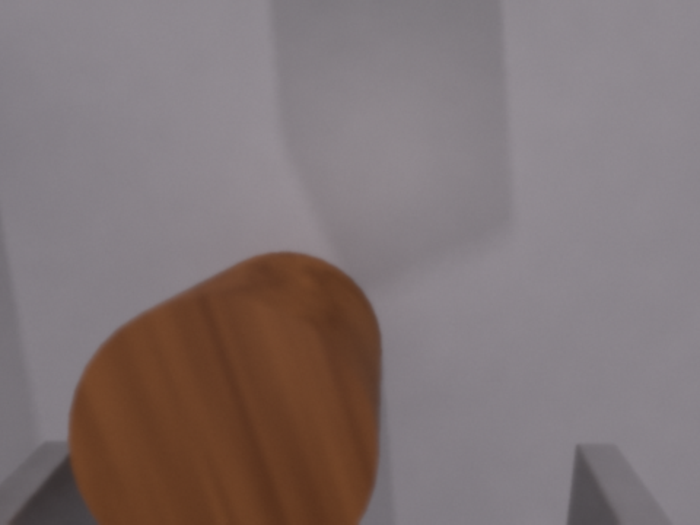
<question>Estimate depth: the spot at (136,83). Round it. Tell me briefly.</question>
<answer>The spot at (136,83) sits about 10 centimeters away.</answer>
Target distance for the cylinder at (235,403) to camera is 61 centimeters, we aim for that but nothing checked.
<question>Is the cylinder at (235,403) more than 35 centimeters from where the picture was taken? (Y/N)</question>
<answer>N.</answer>
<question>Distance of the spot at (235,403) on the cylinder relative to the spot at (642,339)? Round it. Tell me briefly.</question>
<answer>The distance is about 8 centimeters.</answer>
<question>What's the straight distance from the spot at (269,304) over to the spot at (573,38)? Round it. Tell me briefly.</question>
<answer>Looks like 8 centimeters.</answer>
